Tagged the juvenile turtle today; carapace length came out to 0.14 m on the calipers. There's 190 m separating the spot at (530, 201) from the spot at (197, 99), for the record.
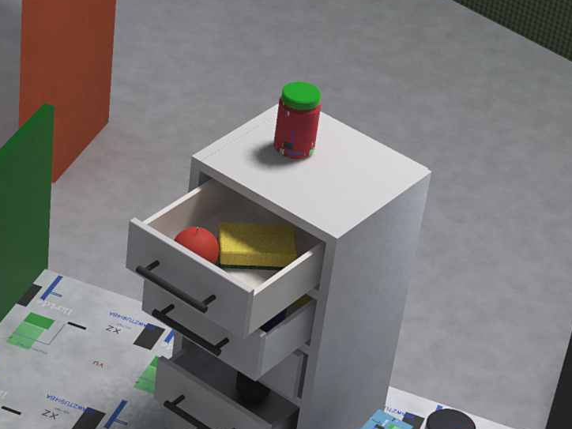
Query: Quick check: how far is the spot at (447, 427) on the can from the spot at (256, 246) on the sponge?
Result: Approximately 0.59 m.
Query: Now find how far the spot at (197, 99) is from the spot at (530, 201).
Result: 190 m can't be right. It looks like about 1.05 m.
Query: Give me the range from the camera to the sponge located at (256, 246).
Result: Approximately 2.6 m.
